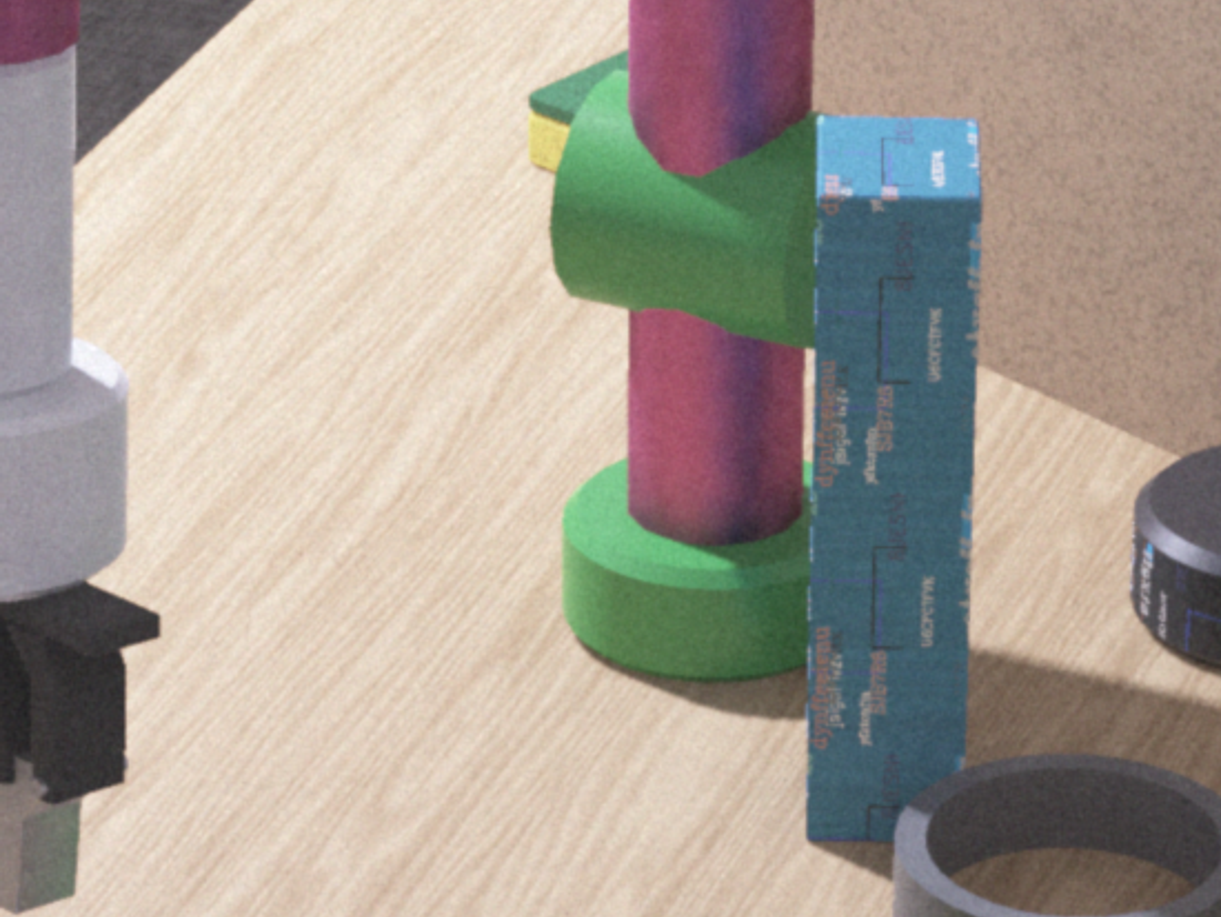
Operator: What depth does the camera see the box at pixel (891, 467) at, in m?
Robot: About 1.69 metres.
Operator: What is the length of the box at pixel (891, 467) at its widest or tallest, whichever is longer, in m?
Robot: About 0.19 metres.
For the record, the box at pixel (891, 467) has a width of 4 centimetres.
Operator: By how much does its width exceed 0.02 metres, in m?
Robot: 0.02 metres.
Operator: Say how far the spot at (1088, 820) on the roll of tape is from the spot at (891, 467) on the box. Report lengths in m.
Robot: About 0.11 metres.
